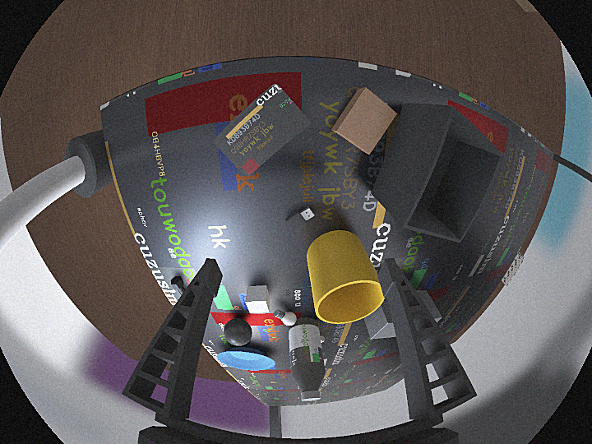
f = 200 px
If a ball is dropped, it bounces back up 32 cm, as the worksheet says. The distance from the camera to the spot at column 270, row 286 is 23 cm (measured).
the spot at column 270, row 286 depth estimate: 23 cm
